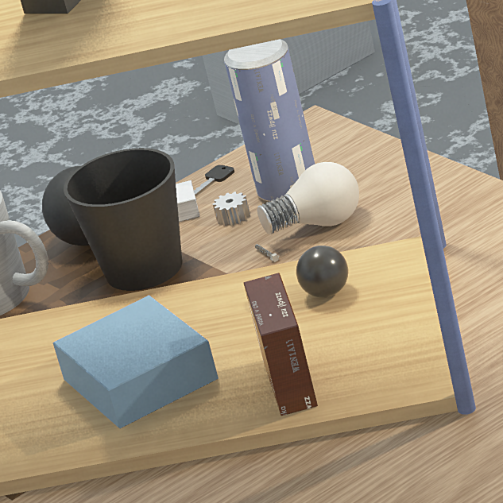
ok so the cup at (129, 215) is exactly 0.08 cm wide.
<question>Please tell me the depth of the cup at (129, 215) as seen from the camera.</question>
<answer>Around 1.97 meters.</answer>
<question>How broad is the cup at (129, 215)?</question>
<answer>0.08 cm can't be right. It looks like about 0.08 meters.</answer>
